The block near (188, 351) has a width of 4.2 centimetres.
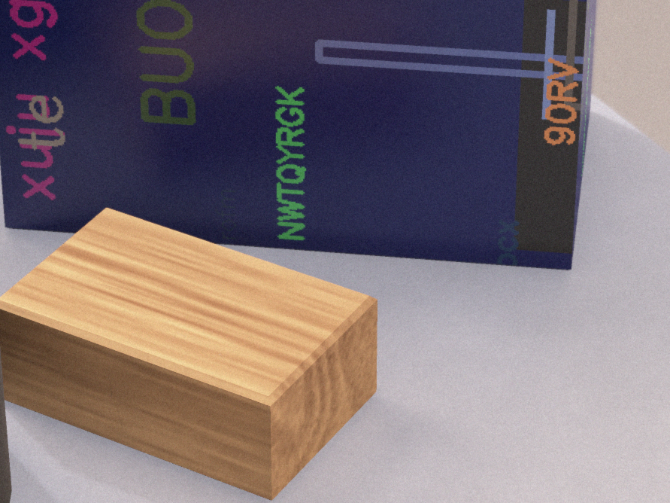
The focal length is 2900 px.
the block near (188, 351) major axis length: 6.7 centimetres.
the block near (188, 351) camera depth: 50.8 centimetres.
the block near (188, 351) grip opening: 4.2 centimetres.
